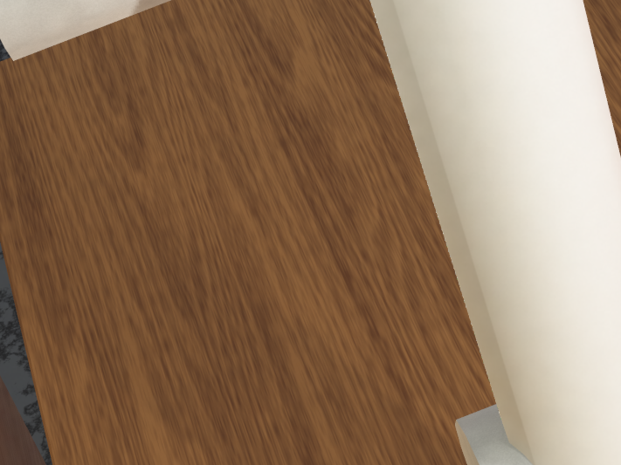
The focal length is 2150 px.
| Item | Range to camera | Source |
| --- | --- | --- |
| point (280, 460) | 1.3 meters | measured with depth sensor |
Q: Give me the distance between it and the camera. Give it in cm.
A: 130
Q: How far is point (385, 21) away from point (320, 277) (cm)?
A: 61.3
